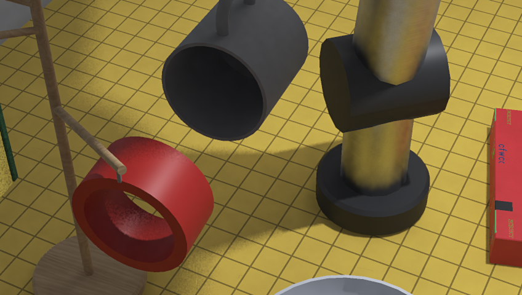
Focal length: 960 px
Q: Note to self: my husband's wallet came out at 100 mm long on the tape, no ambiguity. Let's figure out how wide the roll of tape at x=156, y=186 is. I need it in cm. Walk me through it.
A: Distance ≈ 71.3 cm
Edge pixels: (93, 166), (194, 241)
Apparent span = √((194 - 93)² + (241 - 166)²) = 126 px
Physical span = distance × apparent span / focal length = 71.3 × 126 / 960 = 9.4 cm
